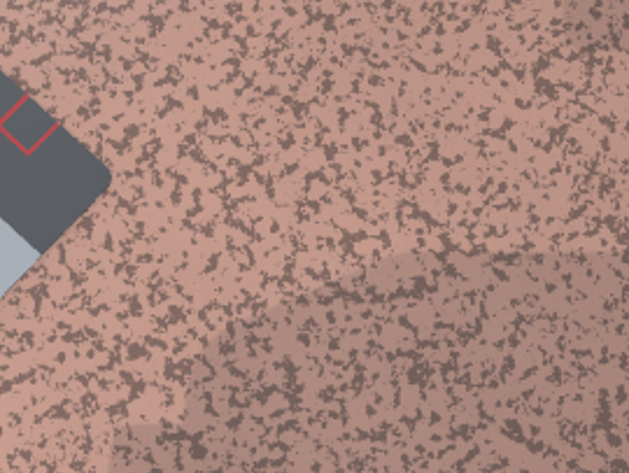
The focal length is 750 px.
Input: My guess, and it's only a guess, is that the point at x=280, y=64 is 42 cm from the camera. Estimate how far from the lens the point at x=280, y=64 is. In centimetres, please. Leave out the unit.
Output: 18.9
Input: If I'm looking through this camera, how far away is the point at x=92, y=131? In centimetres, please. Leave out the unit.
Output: 17.2
